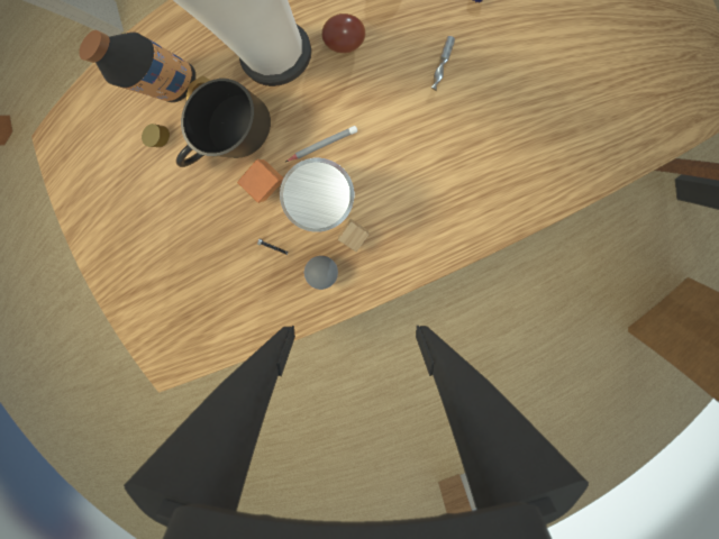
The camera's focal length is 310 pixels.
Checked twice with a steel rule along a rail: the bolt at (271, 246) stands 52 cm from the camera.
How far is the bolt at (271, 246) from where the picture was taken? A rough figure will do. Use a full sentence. The depth of the bolt at (271, 246) is 52 cm.
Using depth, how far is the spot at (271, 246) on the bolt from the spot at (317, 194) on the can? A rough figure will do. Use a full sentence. The direct distance between the spot at (271, 246) on the bolt and the spot at (317, 194) on the can works out to 21 cm.
